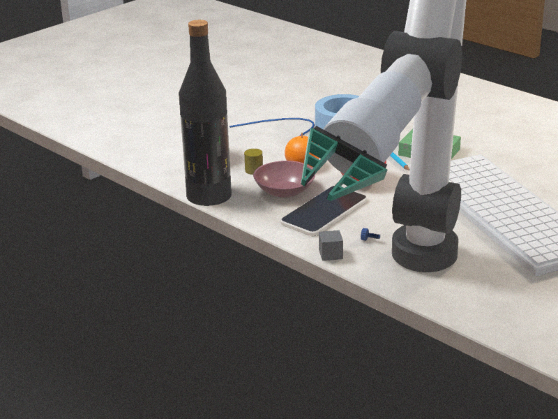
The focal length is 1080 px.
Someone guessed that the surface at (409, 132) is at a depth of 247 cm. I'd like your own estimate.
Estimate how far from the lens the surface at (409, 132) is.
195 cm.
